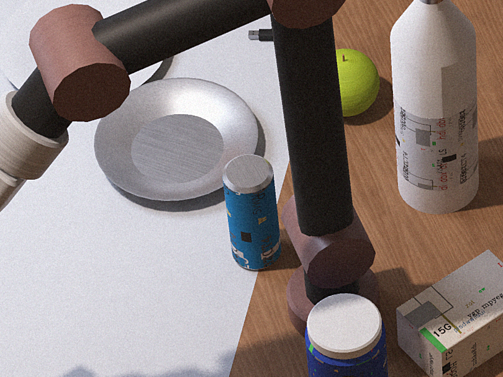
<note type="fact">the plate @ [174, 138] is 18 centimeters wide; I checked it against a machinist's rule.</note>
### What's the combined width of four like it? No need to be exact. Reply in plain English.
Going by the figure you gave, it's 72 centimeters.

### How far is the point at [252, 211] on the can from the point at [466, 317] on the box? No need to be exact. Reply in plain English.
I get 25 centimeters.

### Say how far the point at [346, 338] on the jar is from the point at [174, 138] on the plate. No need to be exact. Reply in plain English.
44 centimeters

